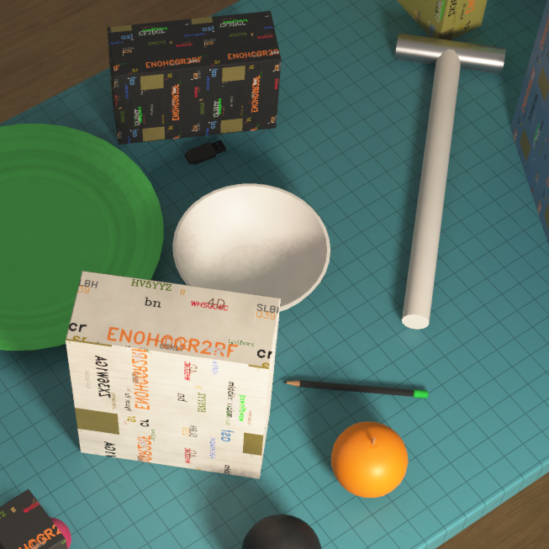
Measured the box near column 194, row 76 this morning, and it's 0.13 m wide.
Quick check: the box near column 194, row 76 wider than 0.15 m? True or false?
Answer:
False.
